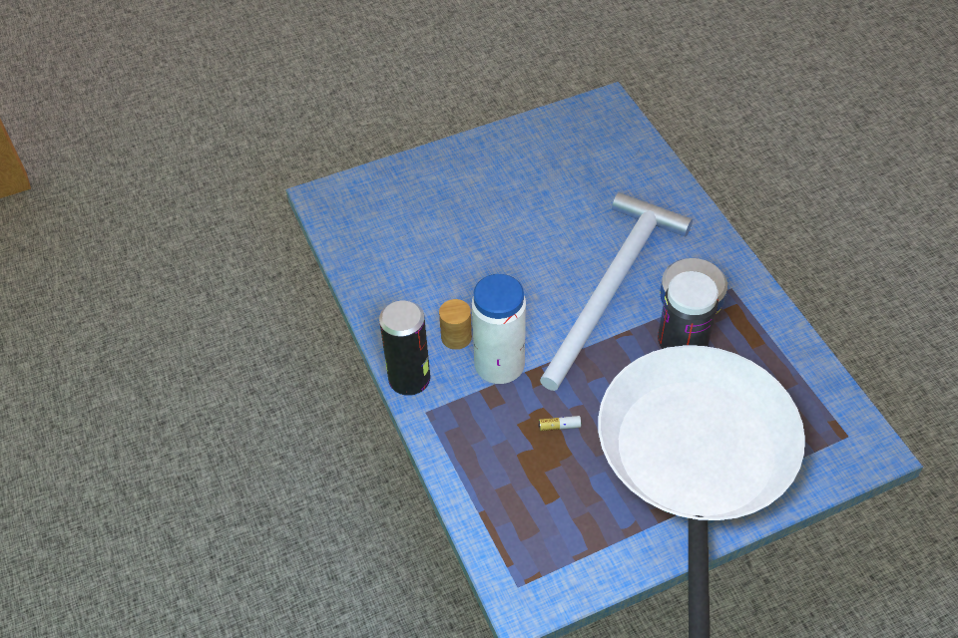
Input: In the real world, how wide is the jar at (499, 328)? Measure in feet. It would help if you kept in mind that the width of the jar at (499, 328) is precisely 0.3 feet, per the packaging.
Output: 0.3
